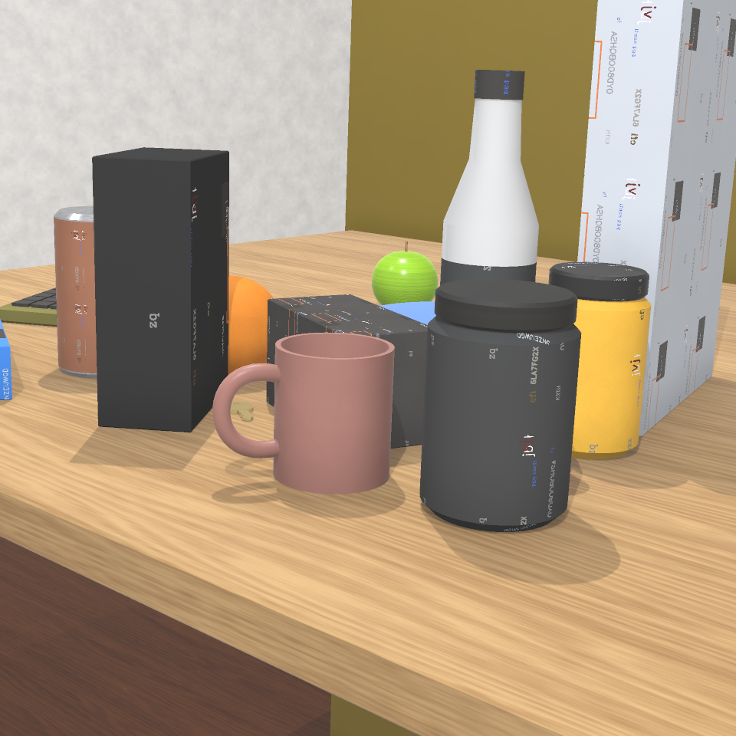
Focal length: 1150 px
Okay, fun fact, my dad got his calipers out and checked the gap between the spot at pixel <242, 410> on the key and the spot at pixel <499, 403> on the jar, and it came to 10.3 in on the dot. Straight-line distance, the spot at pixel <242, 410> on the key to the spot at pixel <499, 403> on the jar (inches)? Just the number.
10.3
